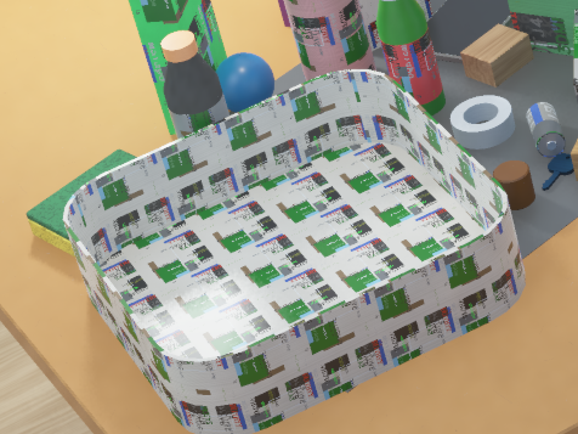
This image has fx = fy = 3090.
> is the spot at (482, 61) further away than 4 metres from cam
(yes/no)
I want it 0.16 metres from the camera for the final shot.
no
